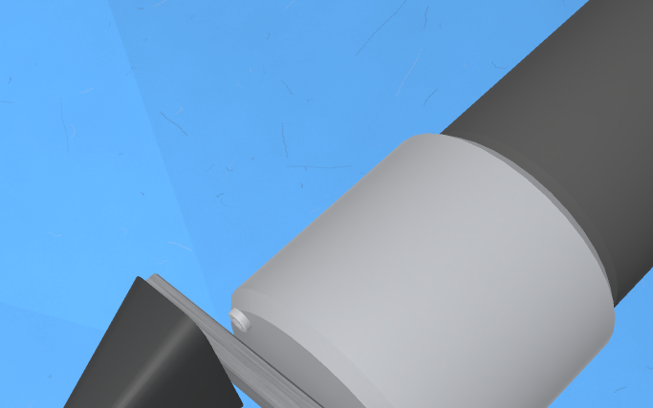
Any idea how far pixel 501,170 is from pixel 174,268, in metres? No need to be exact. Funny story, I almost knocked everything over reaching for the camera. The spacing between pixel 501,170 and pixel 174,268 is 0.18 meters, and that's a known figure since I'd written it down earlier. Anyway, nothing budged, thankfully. 0.18 meters, as you mentioned.
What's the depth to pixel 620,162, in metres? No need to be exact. The depth is 0.19 meters.
